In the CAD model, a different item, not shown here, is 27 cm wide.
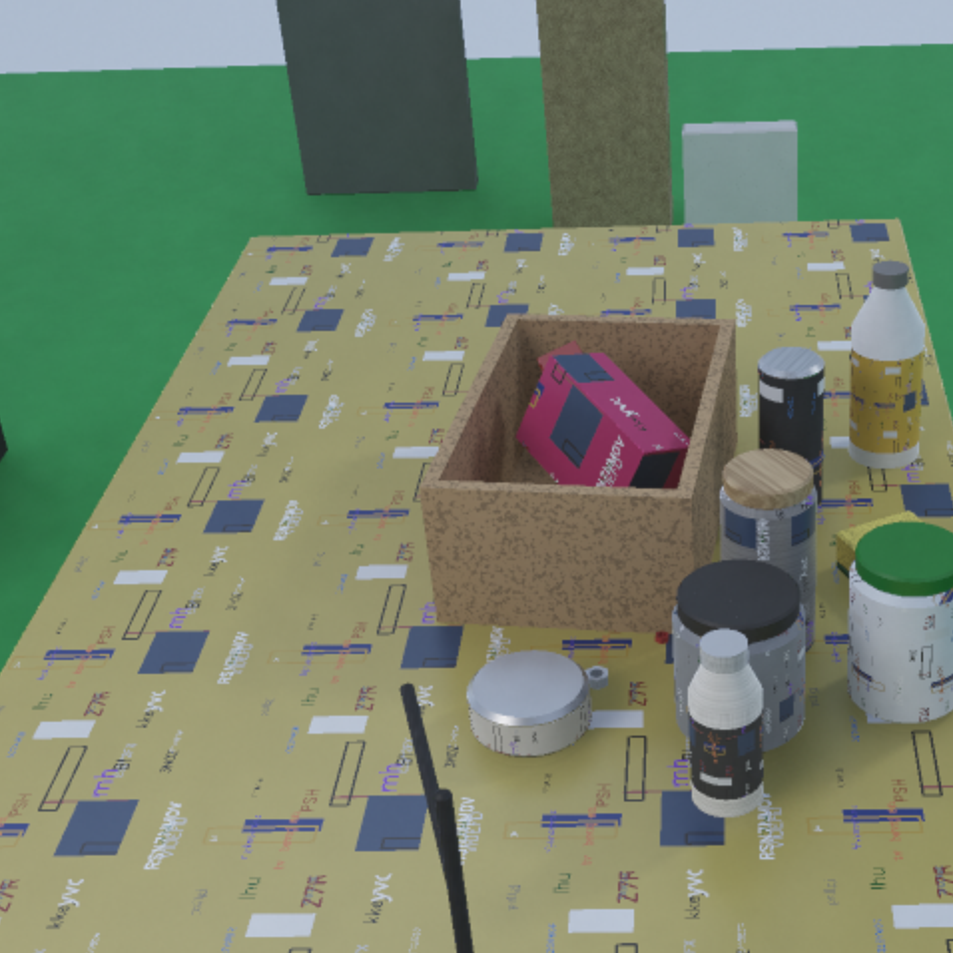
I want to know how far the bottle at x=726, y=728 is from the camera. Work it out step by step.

Actual span: about 4.6 cm
Opposite edges: (688, 723), (762, 723)
Span in the image = 762 - 688 = 74 px
Focal length: about 1700 px
Depth = focal length * actual span / span in the image = 1700 * 4.6 / 74 = 105.7 cm
